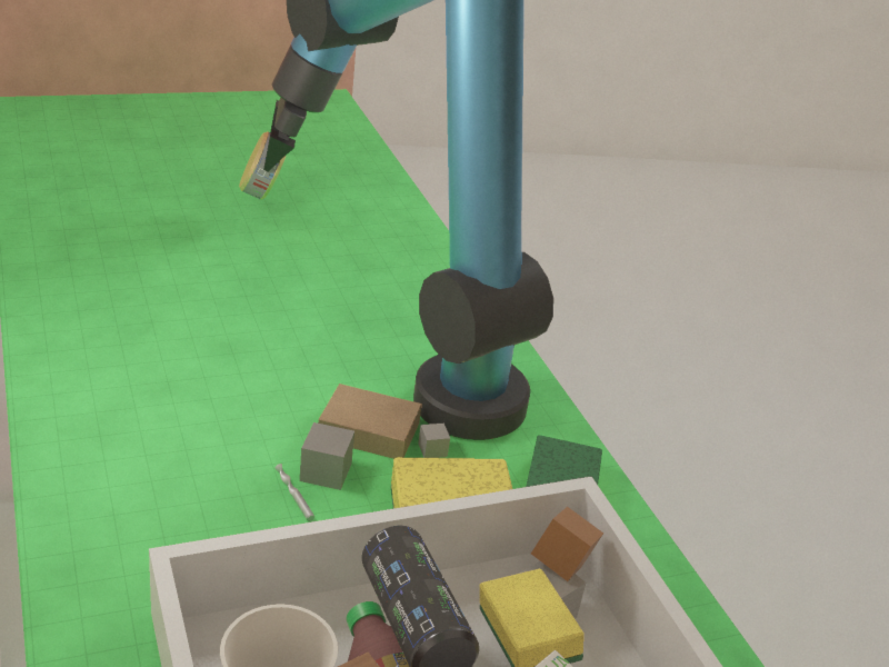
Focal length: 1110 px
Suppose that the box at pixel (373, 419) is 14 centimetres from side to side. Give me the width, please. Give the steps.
Actual span ≈ 14.0 cm, as given
So the width is 14.0 cm.
